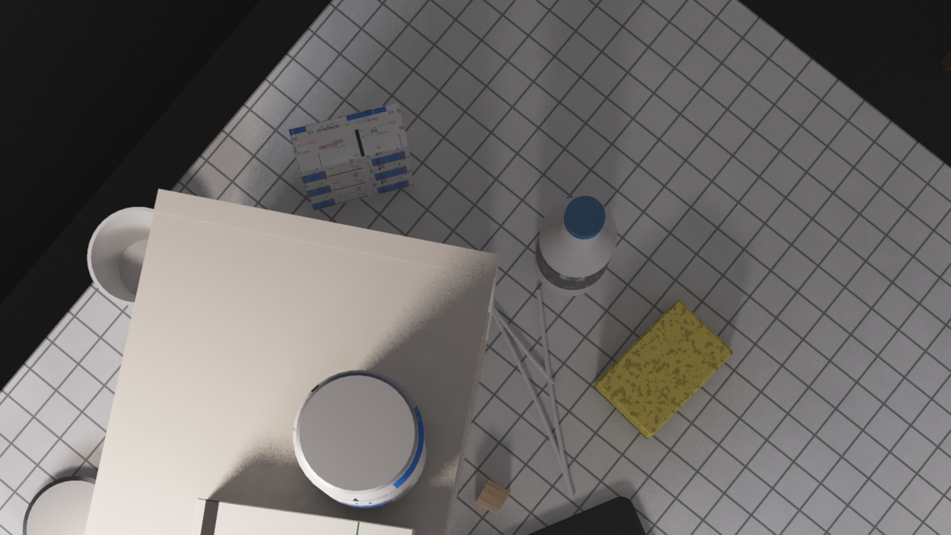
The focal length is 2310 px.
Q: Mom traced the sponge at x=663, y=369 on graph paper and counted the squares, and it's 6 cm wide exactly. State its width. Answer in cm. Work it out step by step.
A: Actual size = 6.0 cm (your figure)
So the width is 6.0 cm.
